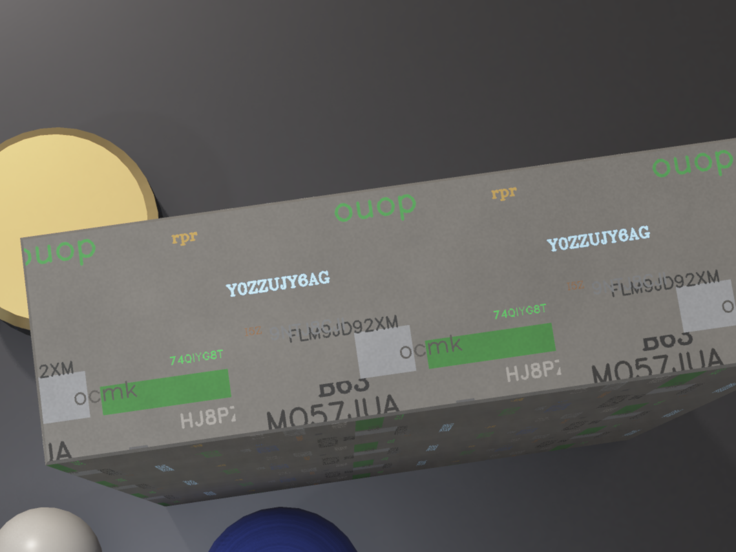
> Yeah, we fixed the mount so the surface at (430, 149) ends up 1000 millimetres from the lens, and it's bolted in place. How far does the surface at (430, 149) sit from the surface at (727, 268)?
The segment joining the surface at (727, 268) and the surface at (430, 149) has a length of 423 millimetres.
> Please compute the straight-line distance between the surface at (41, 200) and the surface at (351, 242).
The surface at (41, 200) and the surface at (351, 242) are 393 millimetres apart.
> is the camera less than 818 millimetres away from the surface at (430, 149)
No
